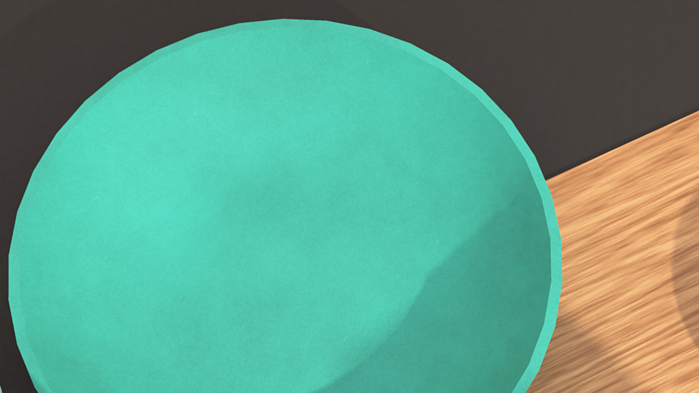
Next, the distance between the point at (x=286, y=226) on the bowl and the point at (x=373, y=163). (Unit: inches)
Approx. 1.3 in
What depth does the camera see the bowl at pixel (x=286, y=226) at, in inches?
Approx. 14.5 in
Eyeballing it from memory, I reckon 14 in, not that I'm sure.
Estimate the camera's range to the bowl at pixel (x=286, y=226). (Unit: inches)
Approx. 14.5 in
